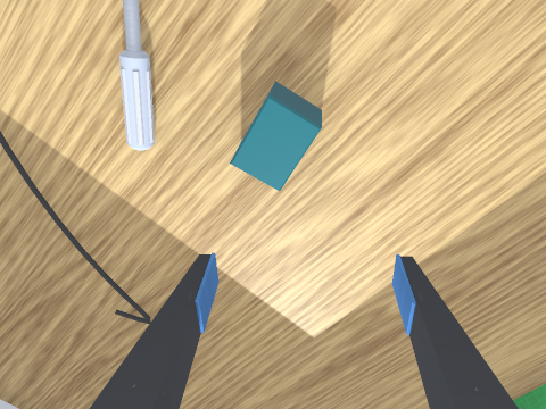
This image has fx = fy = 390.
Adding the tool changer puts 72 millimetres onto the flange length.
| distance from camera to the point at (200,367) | 375 millimetres |
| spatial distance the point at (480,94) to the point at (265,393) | 323 millimetres |
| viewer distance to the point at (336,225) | 288 millimetres |
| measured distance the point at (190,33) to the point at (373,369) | 312 millimetres |
